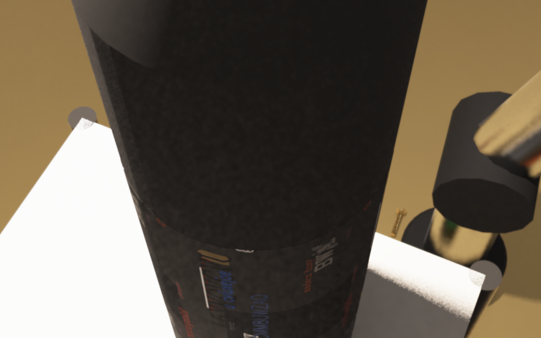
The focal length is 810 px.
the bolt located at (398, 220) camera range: 86 cm.
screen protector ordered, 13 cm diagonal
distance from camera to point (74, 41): 101 cm.
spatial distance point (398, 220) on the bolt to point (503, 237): 11 cm.
